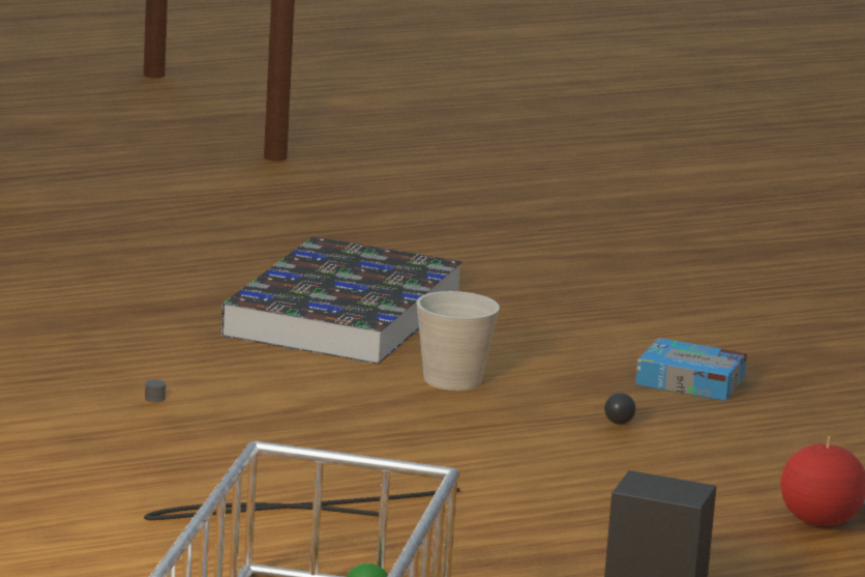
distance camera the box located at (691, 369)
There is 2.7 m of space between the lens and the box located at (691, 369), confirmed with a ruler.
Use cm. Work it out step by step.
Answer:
Distance = 270.0 cm (your figure)
No estimate is needed, so the answer is 270.0 cm.
